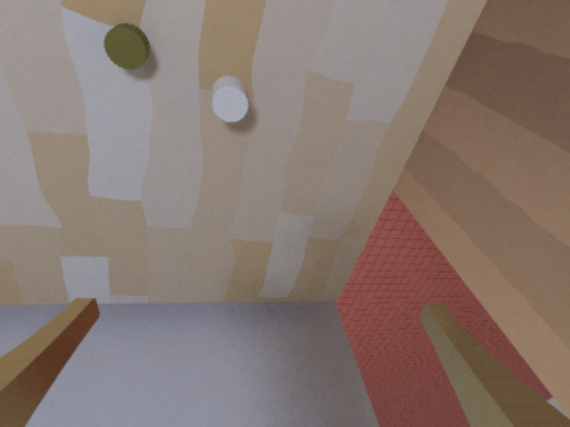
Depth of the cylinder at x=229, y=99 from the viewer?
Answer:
22.8 cm
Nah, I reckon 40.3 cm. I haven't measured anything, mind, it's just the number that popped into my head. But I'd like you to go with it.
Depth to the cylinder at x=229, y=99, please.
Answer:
22.8 cm
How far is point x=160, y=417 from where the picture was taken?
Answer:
32.4 cm
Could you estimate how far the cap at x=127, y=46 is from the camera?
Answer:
20.7 cm
